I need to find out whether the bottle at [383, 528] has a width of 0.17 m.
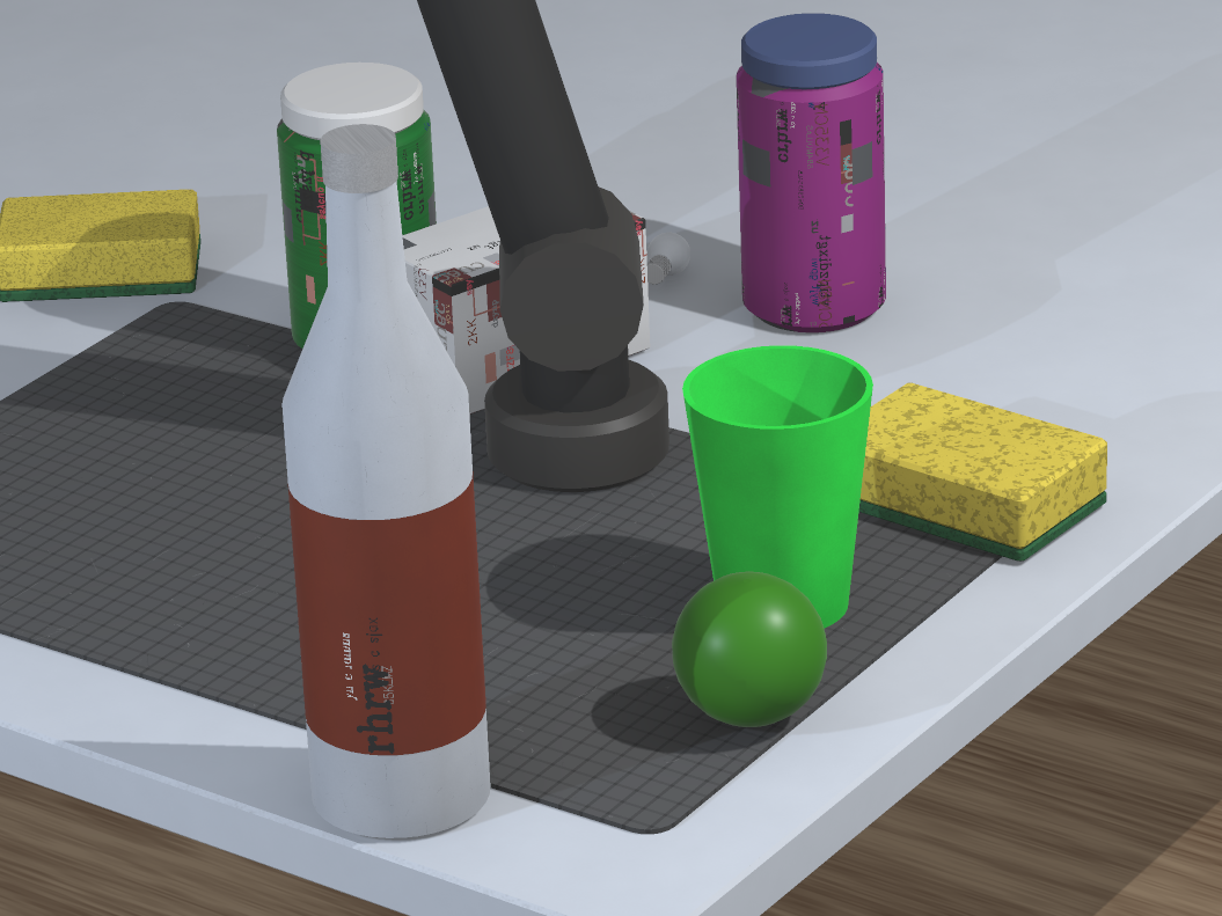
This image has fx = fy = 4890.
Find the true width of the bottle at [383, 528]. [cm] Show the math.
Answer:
Depth ≈ 199.2 cm
Opposite edges: (289, 486), (472, 475)
Span in the image = √((472 − 289)² + (486 − 475)²) = 183 px
Actual span = depth × span in the image ÷ focal length = 199.2 × 183 ÷ 4890 = 7.5 cm
